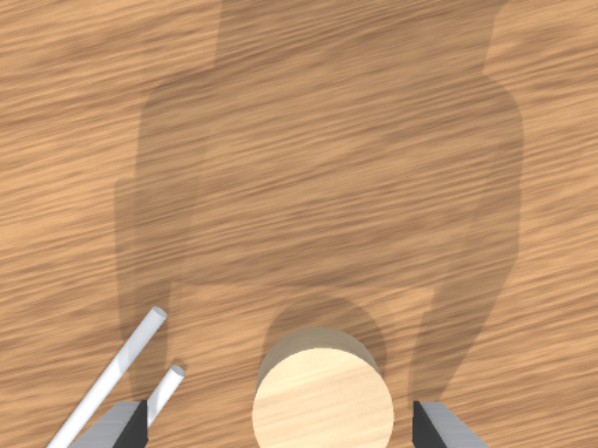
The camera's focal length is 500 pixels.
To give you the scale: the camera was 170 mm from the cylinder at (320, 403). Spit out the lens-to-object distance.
170 mm.
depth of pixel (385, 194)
It's 189 mm away.
